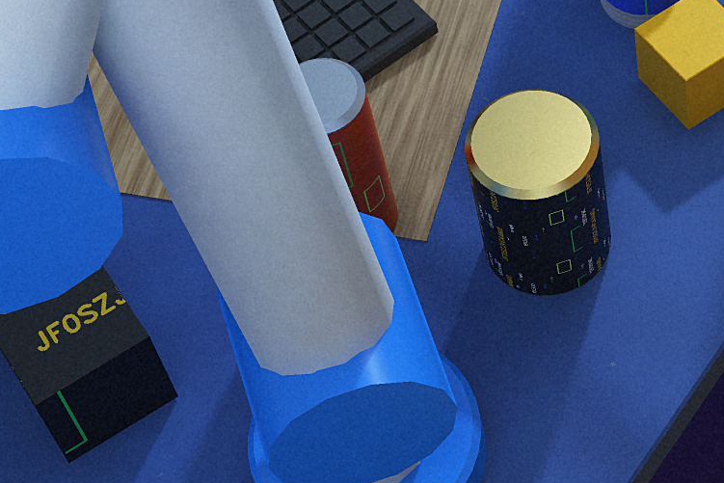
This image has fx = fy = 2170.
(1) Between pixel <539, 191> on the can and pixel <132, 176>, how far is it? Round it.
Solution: 0.3 meters
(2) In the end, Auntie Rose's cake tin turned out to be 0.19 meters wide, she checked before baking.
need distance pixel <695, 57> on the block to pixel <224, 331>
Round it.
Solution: It comes to 0.32 meters.
